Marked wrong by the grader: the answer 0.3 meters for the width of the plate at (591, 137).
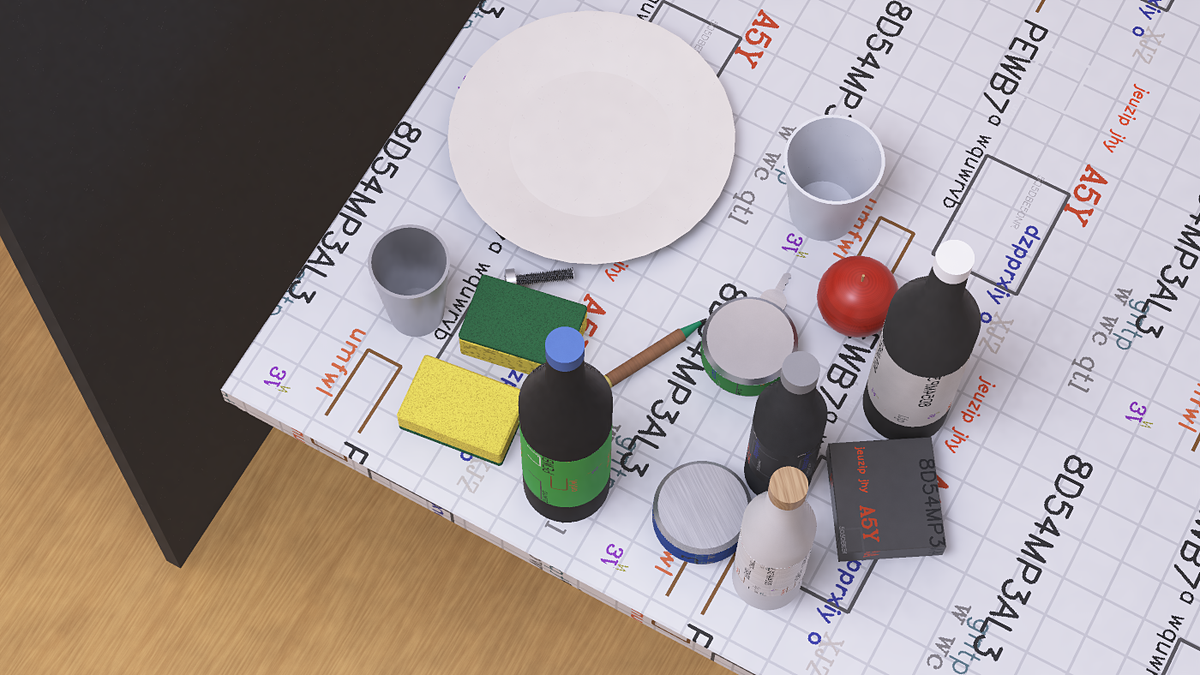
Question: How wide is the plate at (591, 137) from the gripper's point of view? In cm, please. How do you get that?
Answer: Depth ≈ 217.1 cm
Edges: (449, 129), (734, 145)
Apparent span = sqrt((734 - 449)^2 + (145 - 129)^2) = 285 px
Focal length ≈ 2360 px
Physical span = depth * apparent span / focal length = 217.1 * 285 / 2360 = 26.2 cm
